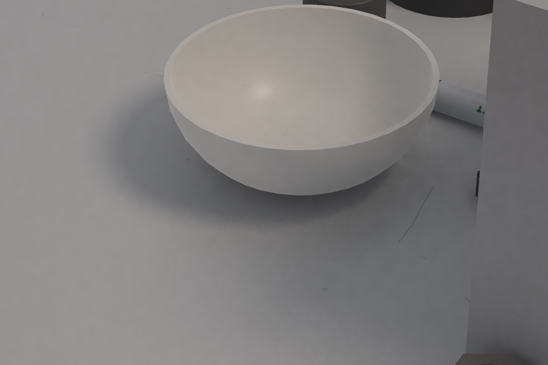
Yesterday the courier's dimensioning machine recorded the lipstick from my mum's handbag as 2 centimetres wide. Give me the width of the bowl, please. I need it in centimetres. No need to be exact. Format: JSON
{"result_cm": 12}

